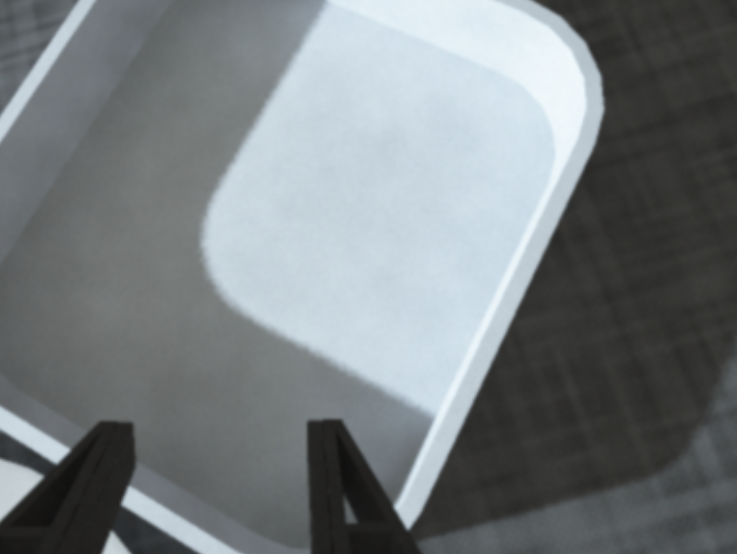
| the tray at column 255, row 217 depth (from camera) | 25 cm |
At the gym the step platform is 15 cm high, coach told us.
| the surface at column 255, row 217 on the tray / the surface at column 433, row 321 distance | 7 cm |
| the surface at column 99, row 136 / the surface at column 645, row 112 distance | 19 cm |
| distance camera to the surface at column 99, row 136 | 26 cm |
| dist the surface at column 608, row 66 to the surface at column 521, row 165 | 5 cm |
